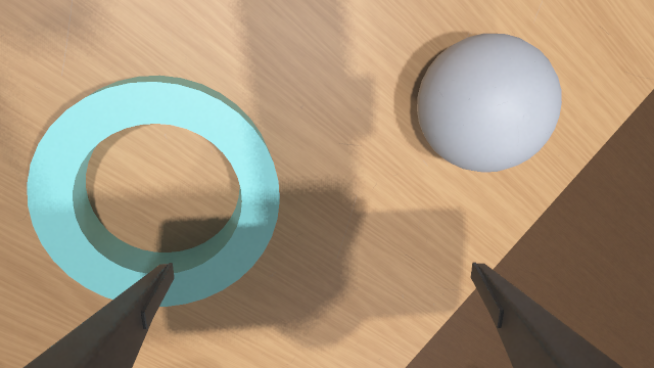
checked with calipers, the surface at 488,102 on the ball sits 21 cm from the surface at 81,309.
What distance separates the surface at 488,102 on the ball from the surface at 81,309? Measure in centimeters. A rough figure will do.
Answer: 21 cm, as you mentioned.
